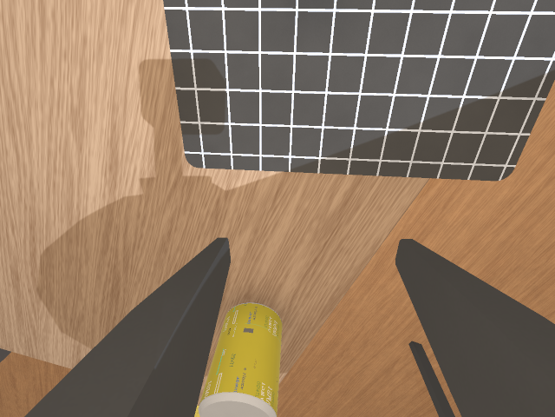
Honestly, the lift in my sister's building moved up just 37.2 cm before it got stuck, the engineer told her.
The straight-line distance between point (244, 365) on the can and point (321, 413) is 215.9 cm.
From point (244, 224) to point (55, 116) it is 19.7 cm.
